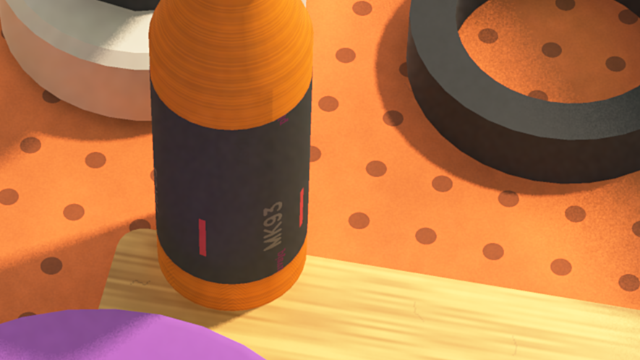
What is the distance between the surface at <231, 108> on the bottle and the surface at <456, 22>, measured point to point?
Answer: about 17.2 cm
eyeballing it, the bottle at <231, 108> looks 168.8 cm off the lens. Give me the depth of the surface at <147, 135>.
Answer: about 92.4 cm
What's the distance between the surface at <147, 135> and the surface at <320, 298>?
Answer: about 9.1 cm
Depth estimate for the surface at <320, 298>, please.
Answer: about 88.2 cm
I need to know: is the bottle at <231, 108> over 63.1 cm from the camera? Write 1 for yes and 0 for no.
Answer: 1
